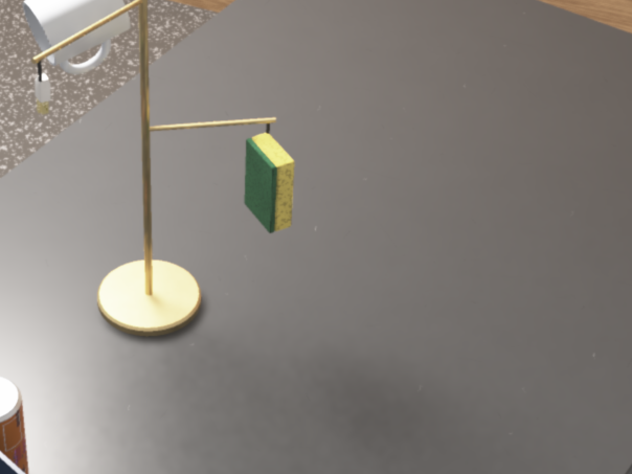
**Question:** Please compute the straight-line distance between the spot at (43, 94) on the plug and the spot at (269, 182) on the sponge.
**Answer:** ~0.3 m

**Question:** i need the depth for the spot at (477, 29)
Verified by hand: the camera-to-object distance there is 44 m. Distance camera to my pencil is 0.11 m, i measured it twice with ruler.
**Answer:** About 2.4 m, going by the photo. Is 44 m a typo?

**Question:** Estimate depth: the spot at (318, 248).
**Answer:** ~2 m

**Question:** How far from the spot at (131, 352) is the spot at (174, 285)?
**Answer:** ~0.1 m

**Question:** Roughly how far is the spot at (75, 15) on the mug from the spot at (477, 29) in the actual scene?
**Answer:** ~0.8 m

